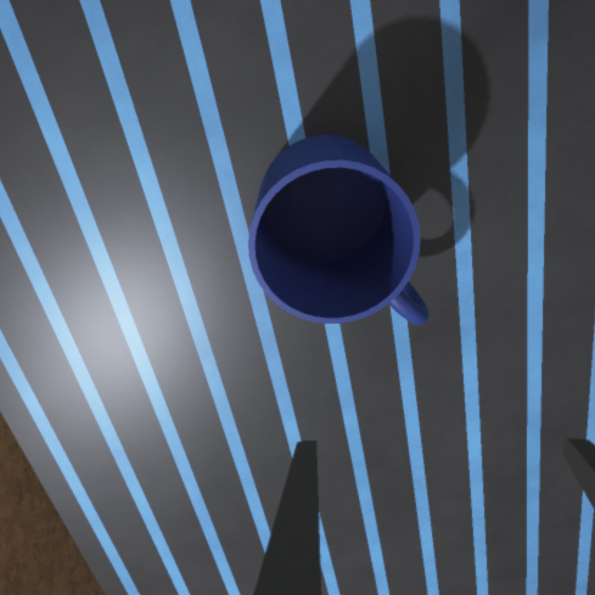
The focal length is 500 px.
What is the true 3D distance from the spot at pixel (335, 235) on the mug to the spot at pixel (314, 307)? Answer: Approx. 2.7 inches
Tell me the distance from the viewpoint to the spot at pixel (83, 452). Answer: Approx. 14.8 inches
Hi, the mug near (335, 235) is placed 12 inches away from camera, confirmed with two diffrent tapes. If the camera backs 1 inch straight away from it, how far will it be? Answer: 13 inches
